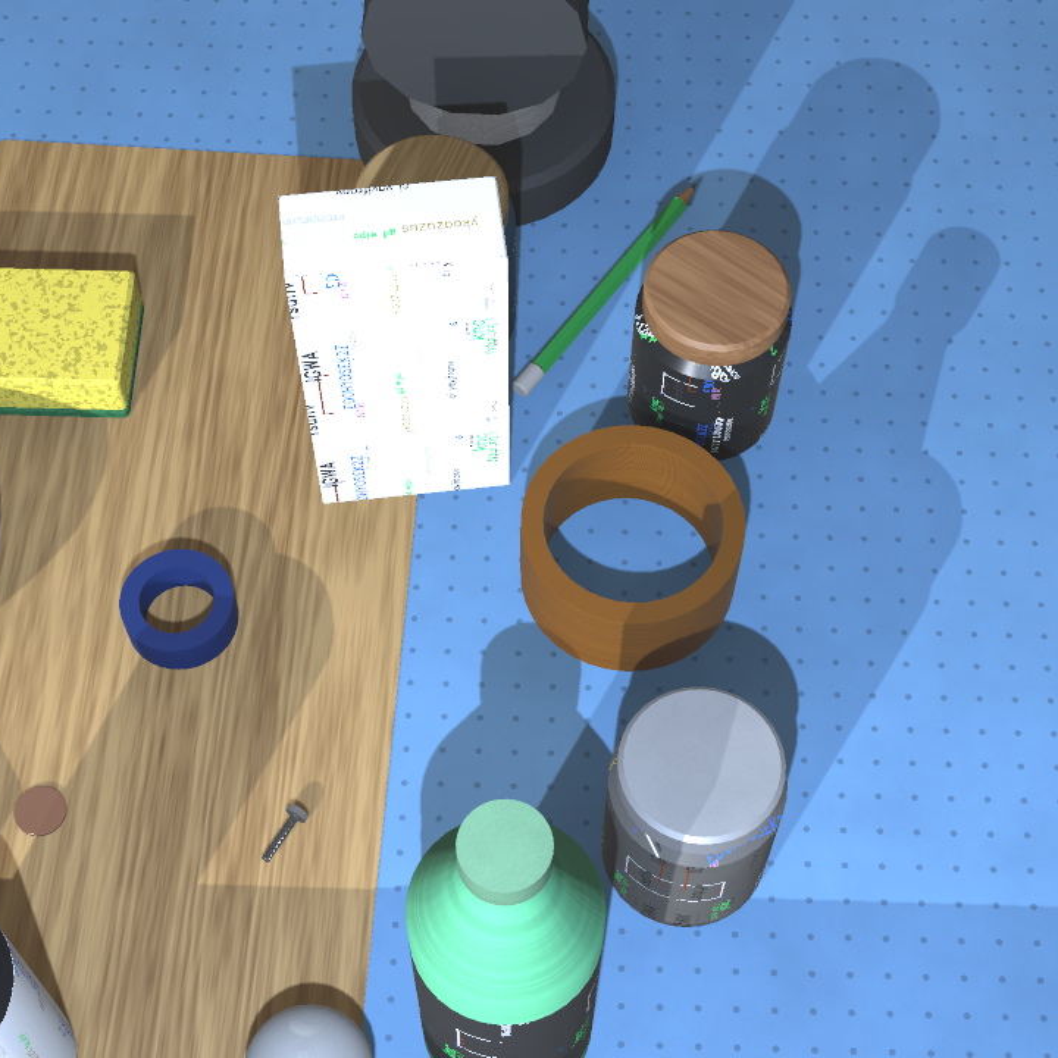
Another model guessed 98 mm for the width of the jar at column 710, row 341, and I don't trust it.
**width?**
65 mm

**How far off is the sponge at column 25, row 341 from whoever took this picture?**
919 mm

